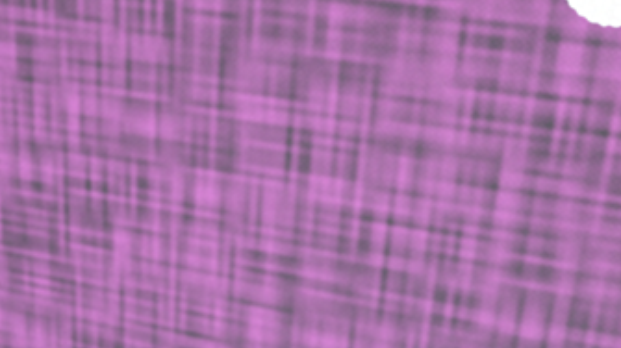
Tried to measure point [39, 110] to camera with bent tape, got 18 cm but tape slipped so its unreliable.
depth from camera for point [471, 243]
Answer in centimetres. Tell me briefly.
Around 20 centimetres.

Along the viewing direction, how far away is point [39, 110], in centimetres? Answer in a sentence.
That's 21.5 centimetres.

